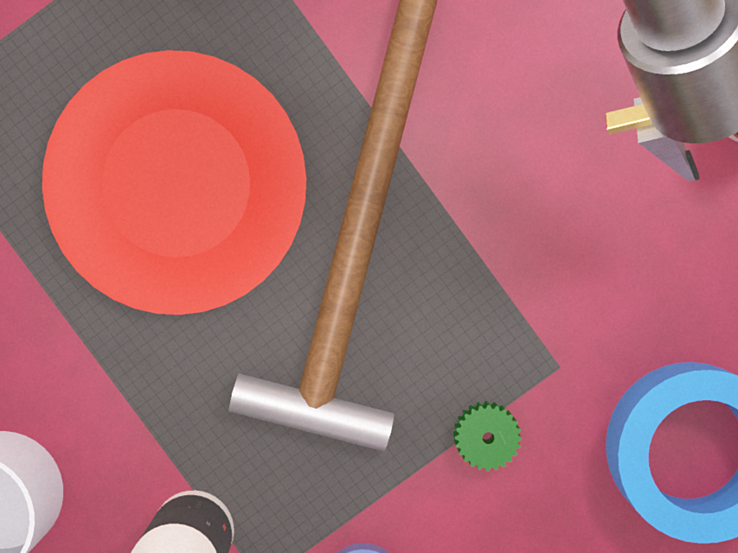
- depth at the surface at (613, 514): 100.8 centimetres
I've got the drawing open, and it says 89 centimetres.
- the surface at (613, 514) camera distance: 89 centimetres
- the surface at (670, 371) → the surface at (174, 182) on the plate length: 31.8 centimetres
